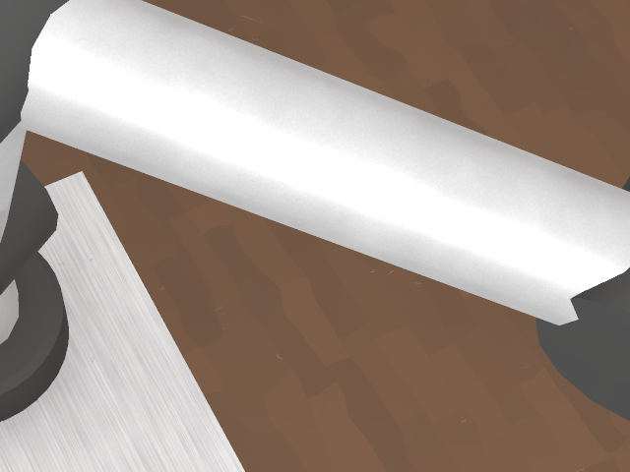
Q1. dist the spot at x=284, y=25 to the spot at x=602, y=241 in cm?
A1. Straight-line distance, the spot at x=284, y=25 to the spot at x=602, y=241: 136.5cm.

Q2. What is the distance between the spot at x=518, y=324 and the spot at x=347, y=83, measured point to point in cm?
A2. The direct distance between the spot at x=518, y=324 and the spot at x=347, y=83 works out to 116.5cm.

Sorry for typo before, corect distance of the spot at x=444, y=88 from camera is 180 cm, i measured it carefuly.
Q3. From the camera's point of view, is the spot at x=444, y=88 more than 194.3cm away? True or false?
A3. False

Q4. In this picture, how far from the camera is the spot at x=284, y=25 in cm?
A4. Measured from the camera, the spot at x=284, y=25 is 184.2cm away.

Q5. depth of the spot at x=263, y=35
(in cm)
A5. The range from the camera to the spot at x=263, y=35 is 183.4cm.

